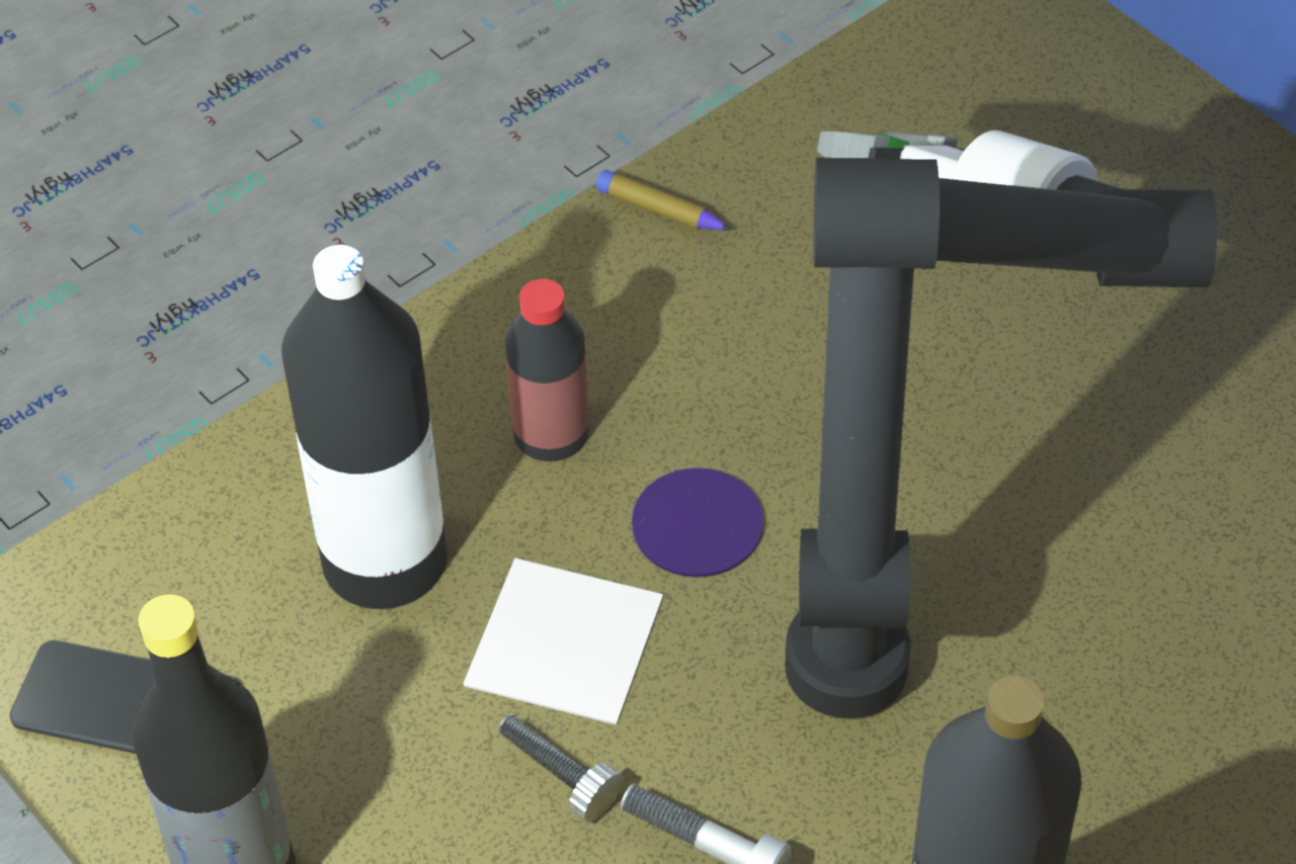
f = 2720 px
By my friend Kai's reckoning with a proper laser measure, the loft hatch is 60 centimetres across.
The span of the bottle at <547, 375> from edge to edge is 5 centimetres.
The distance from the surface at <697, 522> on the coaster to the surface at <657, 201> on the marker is 30 centimetres.
